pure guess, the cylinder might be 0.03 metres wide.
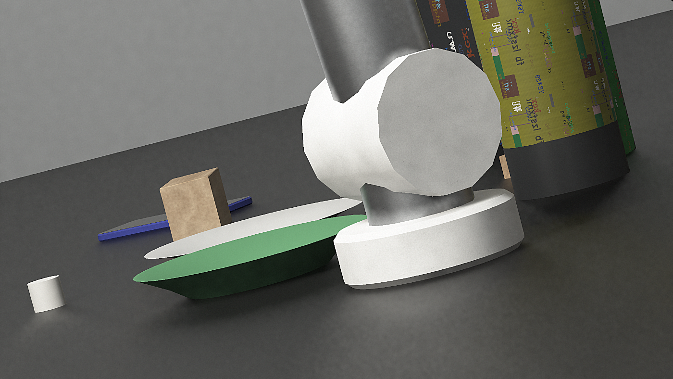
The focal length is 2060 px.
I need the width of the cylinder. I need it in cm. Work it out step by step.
Depth ≈ 163.4 cm
Endpoints: (31, 298), (62, 289)
Apparent size = √((62 − 31)² + (298 − 289)²) = 32 px
Physical size = depth × apparent size / focal length = 163.4 × 32 / 2060 = 2.5 cm
